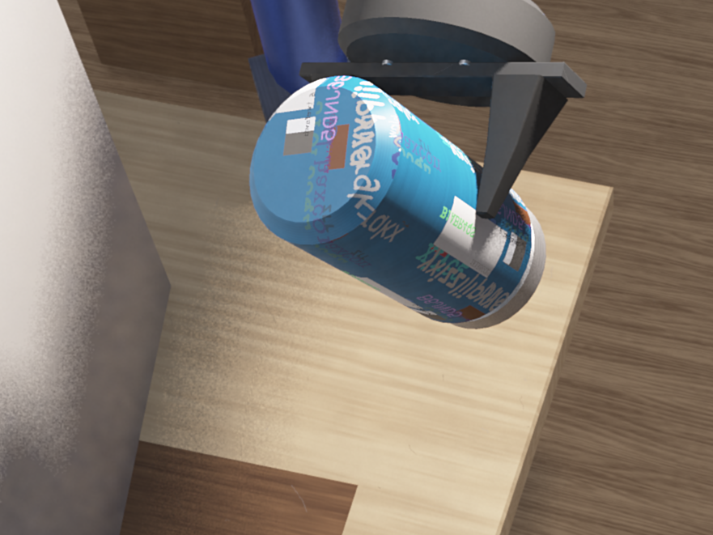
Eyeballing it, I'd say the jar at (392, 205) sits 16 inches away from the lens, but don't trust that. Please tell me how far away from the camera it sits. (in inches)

20.2 inches

